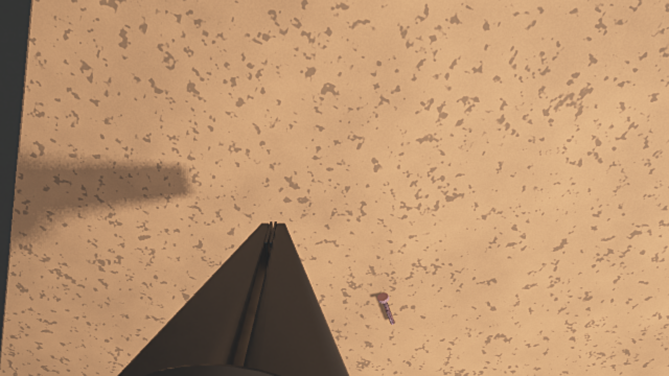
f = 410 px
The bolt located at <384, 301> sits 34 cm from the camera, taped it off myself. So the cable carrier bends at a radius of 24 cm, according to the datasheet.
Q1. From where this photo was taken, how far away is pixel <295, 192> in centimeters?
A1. 31 cm

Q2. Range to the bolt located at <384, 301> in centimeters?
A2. 34 cm

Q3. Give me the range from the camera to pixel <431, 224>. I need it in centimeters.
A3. 32 cm

